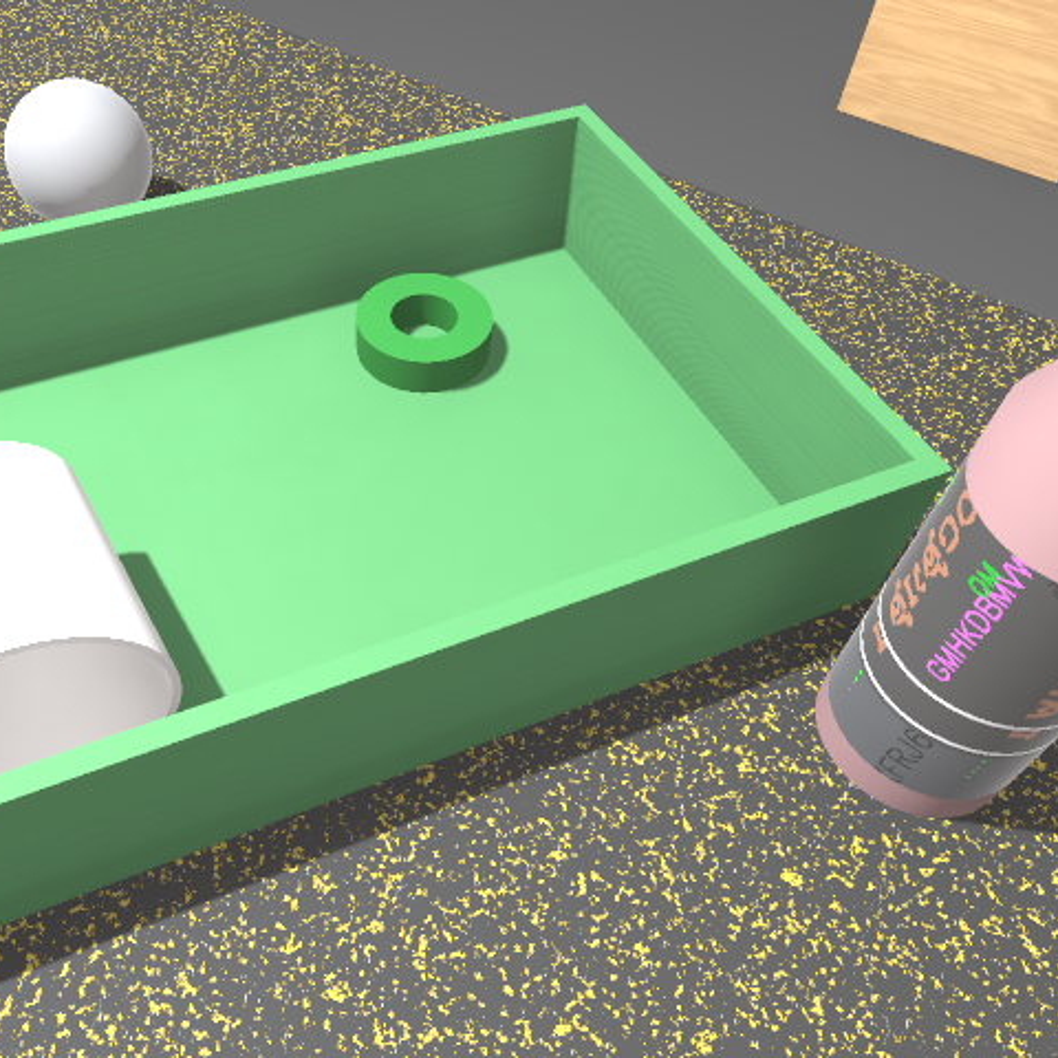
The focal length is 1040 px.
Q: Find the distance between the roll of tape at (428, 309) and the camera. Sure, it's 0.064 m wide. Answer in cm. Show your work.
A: Actual size ≈ 6.4 cm (given)
Edge pixels: (358, 332), (490, 332)
Size in pixels = 490 - 358 = 132 px
Distance = focal length × actual size / size in pixels = 1040 × 6.4 / 132 = 50.4 cm
